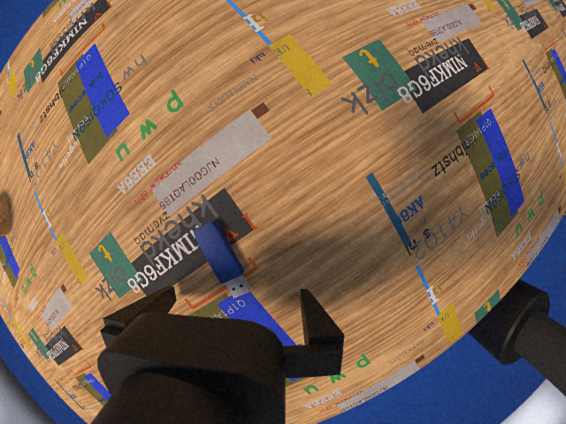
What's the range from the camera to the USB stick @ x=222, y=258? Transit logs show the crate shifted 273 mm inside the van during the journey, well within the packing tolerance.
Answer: 136 mm
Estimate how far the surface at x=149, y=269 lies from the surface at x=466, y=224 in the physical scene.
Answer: 225 mm
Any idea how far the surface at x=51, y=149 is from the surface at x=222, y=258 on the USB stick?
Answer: 175 mm
